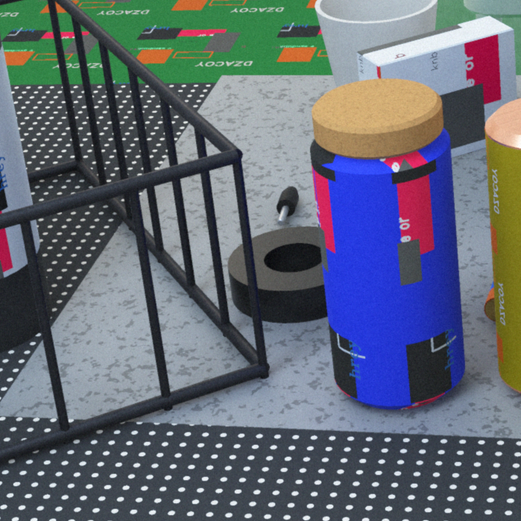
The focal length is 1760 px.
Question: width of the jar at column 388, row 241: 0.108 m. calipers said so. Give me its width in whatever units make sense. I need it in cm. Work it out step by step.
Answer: True size = 10.8 cm, as given
There's nothing to calculate: the width is 10.8 cm.
